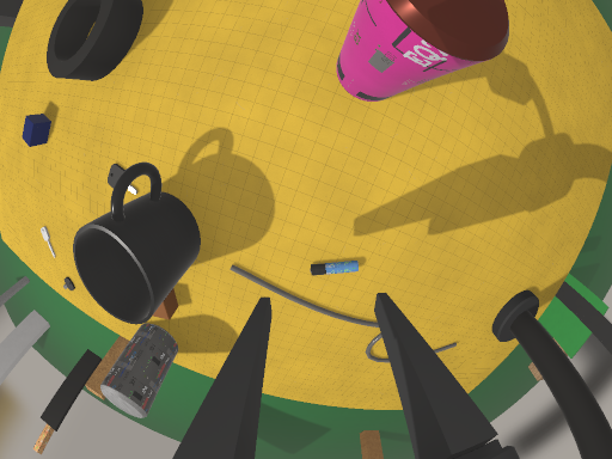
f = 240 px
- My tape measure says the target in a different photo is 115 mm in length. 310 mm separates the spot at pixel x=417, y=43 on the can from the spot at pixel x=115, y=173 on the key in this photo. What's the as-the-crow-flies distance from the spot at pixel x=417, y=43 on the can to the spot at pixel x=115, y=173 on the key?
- 310 mm
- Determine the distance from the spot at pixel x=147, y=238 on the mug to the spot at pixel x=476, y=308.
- 424 mm
